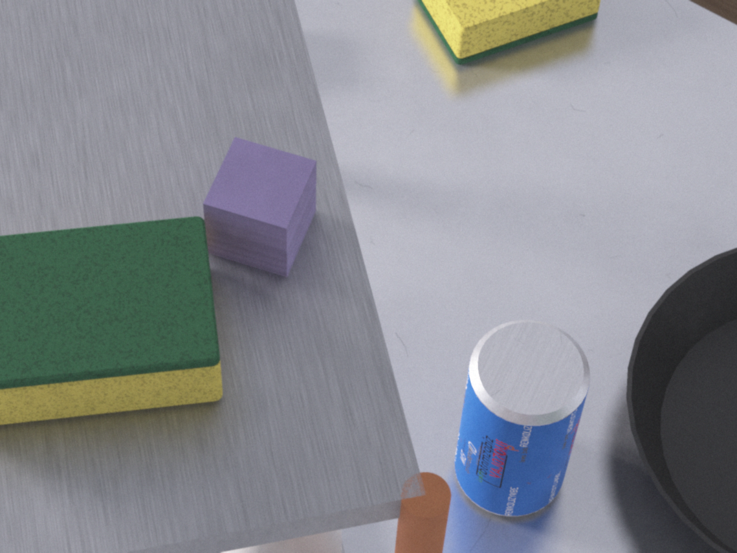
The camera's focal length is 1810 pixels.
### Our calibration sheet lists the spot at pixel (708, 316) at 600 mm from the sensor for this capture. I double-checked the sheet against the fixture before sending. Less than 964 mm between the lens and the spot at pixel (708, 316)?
yes

